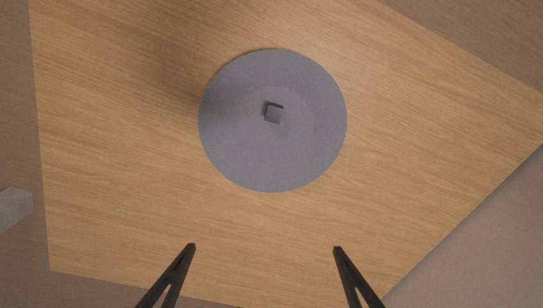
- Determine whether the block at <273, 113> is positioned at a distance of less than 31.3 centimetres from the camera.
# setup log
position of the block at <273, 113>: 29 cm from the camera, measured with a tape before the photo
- yes
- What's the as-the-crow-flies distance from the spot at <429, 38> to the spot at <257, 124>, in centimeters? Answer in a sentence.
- The direct distance between the spot at <429, 38> and the spot at <257, 124> works out to 26.5 centimetres.
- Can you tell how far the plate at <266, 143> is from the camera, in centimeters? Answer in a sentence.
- The z-distance from the camera to the plate at <266, 143> is 33.5 centimetres.
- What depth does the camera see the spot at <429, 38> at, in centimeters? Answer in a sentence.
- In camera coordinates, the spot at <429, 38> has a depth of 27.9 centimetres.
